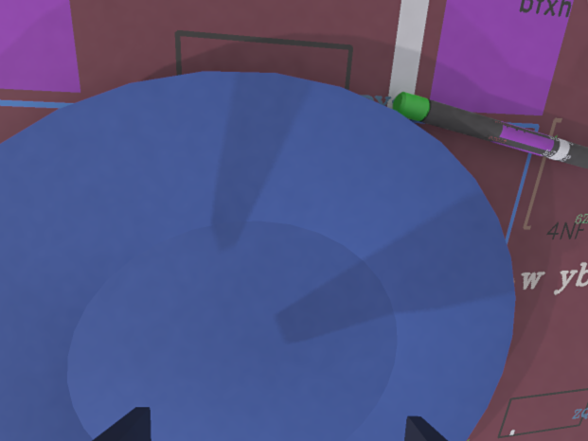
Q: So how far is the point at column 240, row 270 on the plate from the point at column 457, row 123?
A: Around 0.1 metres, point to point.
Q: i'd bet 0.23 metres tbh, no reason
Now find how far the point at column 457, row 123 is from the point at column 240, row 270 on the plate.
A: Roughly 0.1 metres in a straight line.
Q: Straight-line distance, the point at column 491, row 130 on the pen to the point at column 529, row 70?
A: Roughly 0.03 metres in a straight line.
